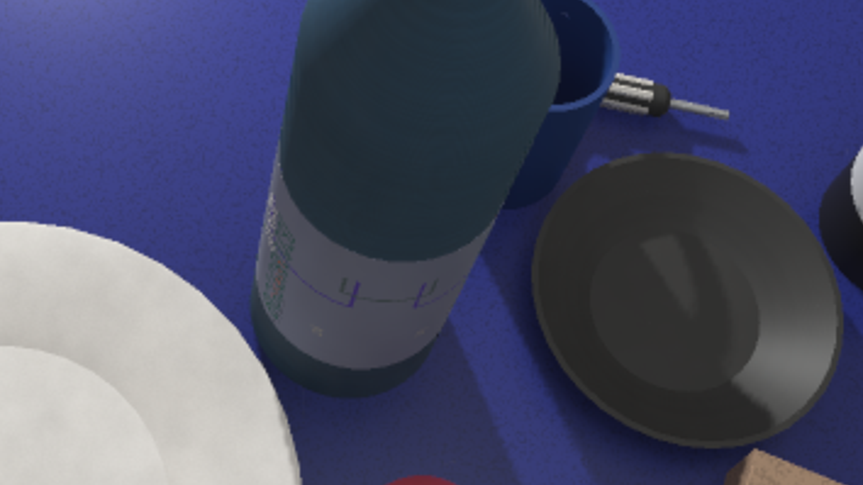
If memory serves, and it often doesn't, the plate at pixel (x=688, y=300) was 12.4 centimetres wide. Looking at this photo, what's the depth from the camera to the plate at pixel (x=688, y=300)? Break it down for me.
Actual size ≈ 14.3 cm
Edge pixels: (572, 185), (803, 416)
Size in the image = sqrt((803 - 572)^2 + (416 - 185)^2) = 327 px
Focal length ≈ 1580 px
Depth = focal length * actual size / size in the image = 1580 * 14.3 / 327 = 69.1 cm
